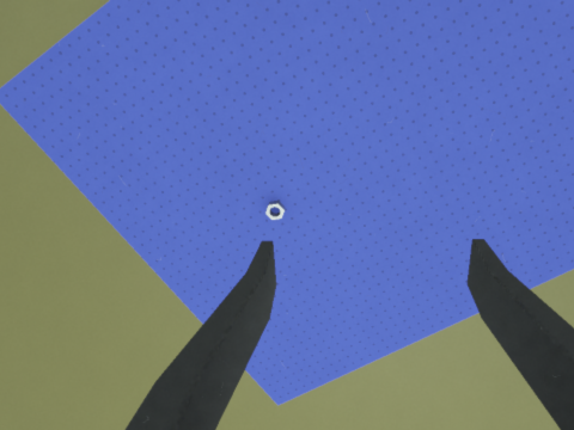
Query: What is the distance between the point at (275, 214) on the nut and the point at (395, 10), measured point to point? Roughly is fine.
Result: Somewhere around 17 cm.
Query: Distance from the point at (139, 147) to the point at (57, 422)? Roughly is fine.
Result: Approximately 32 cm.
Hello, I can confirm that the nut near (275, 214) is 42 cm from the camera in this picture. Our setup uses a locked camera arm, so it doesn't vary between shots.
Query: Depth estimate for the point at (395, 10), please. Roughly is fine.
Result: It's 34 cm away.
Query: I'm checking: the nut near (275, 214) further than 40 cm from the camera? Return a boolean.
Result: true
